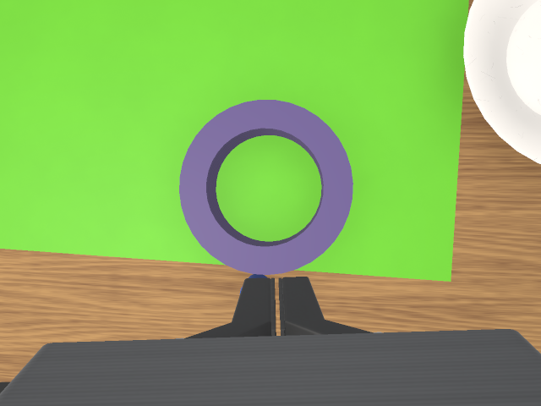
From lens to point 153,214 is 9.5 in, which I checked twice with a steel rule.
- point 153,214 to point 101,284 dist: 2.7 in
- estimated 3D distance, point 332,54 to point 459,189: 5 in
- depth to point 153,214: 9.5 in
